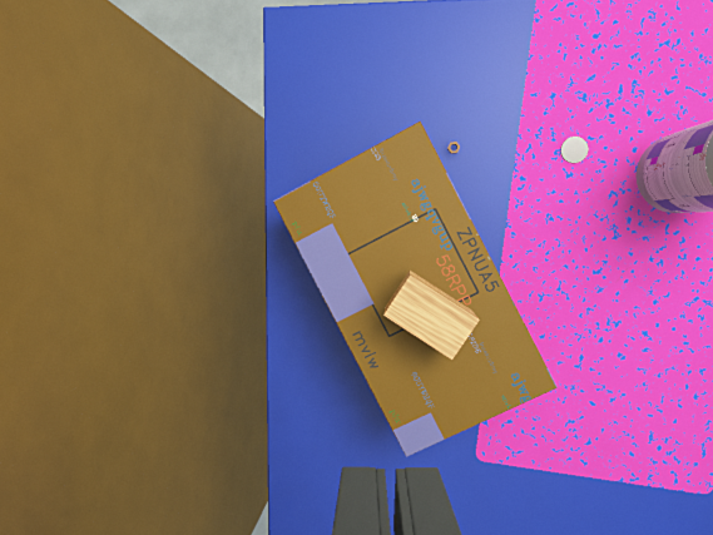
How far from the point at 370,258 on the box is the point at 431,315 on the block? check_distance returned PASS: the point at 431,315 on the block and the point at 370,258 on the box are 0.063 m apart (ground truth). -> 0.063 m
